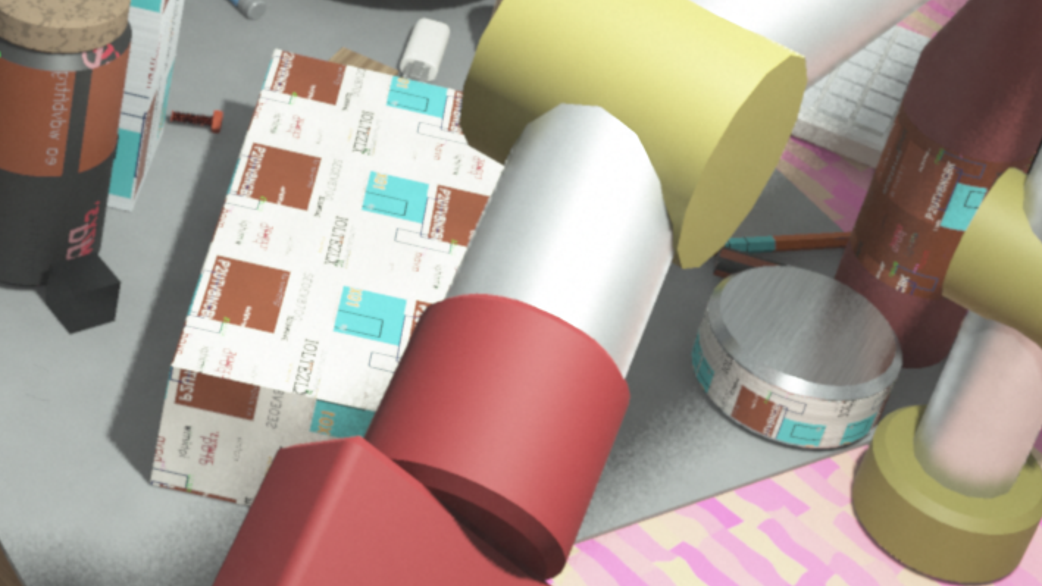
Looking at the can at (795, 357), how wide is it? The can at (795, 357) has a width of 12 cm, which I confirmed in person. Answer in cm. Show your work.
Real size = 12.0 cm (given)
No estimate is needed, so the answer is 12.0 cm.
